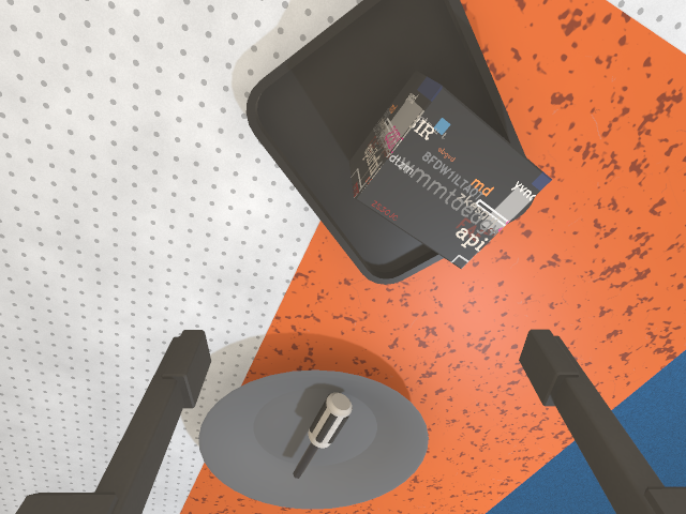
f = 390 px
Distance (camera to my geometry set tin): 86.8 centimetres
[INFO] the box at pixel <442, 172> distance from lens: 17.4 centimetres.
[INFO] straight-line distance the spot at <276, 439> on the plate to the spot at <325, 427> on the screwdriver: 7.3 centimetres.
